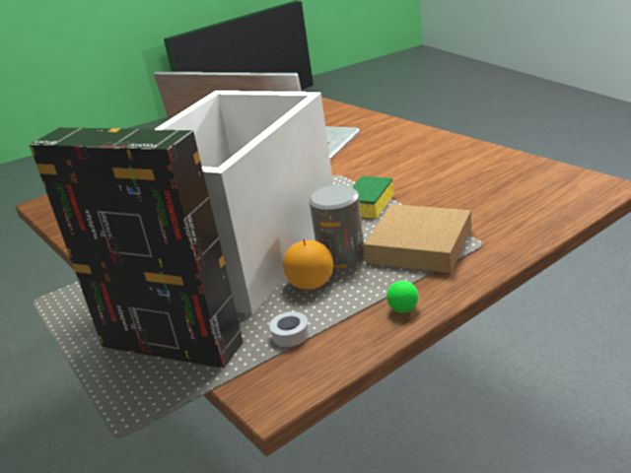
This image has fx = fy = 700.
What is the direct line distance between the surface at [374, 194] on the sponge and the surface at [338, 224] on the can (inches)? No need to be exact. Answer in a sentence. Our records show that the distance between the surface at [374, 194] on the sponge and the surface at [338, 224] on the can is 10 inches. The distance from the surface at [374, 194] on the sponge to the surface at [338, 224] on the can is 10 inches.
